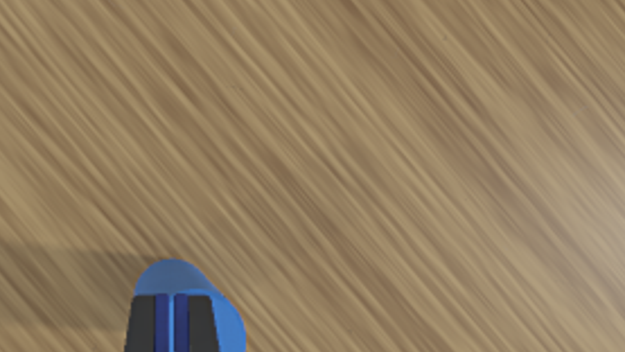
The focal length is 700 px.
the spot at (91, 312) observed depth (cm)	25.9
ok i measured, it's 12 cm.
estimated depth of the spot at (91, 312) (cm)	12
